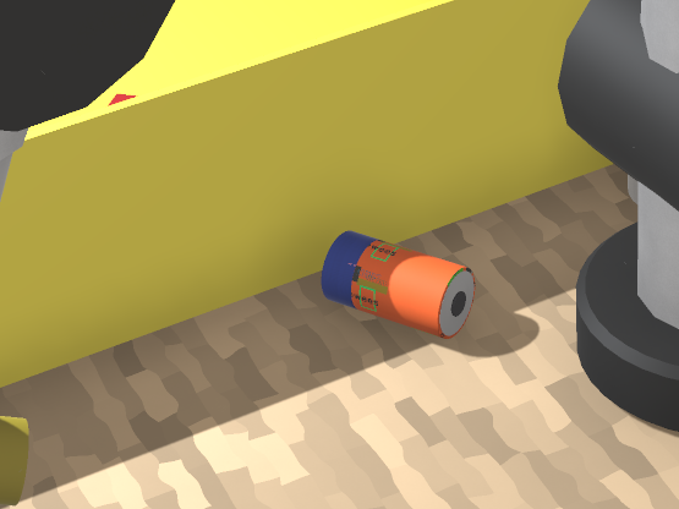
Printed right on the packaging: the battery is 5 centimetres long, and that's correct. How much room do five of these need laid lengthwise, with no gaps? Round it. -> 25 centimetres
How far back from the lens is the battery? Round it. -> 73 centimetres
